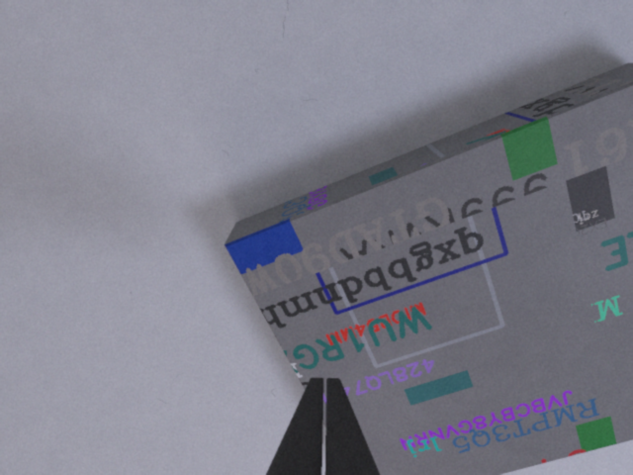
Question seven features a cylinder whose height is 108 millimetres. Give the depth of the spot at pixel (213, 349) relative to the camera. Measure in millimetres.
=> approximately 188 millimetres
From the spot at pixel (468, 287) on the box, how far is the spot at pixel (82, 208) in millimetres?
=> approximately 146 millimetres
